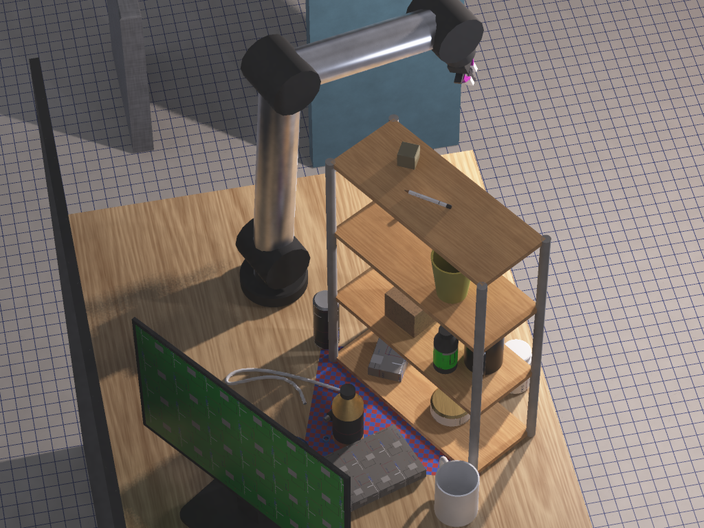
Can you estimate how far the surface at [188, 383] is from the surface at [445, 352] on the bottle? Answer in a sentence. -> The 3D distance between the surface at [445, 352] on the bottle and the surface at [188, 383] comes to 0.49 m.
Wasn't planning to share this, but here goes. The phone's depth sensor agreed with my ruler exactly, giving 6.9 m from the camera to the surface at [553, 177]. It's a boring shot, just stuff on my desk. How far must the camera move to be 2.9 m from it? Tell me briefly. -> That comes to 4 m.
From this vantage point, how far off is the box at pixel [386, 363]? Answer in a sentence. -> The box at pixel [386, 363] has a depth from the camera of 5.42 m.
